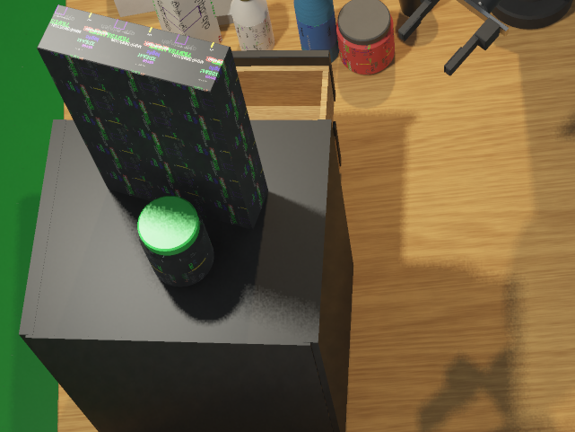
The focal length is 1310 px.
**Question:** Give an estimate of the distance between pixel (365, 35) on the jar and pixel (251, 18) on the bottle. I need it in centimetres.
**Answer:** Around 18 cm.

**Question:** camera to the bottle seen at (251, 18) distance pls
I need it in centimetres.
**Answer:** Around 204 cm.

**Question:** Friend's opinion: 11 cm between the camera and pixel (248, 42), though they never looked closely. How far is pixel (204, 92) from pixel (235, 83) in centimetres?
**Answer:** Around 7 cm.

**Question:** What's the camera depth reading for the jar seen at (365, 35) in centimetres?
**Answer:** Around 202 cm.

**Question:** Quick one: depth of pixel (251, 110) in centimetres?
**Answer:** Around 191 cm.

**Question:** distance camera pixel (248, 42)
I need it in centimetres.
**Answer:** Around 210 cm.

